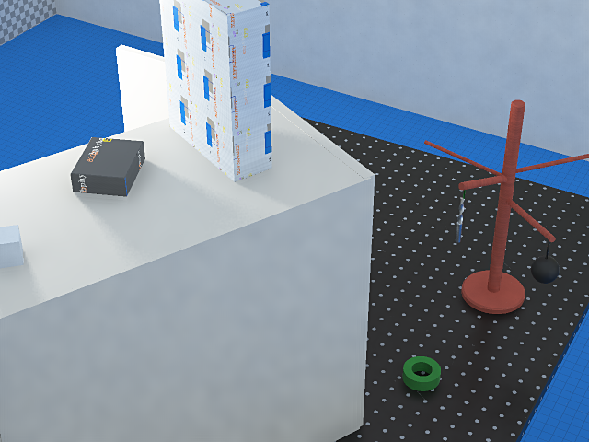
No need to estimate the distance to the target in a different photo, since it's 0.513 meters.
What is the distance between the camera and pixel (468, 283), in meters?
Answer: approximately 1.865 meters
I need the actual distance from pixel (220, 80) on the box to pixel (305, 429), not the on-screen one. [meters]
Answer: approximately 0.535 meters
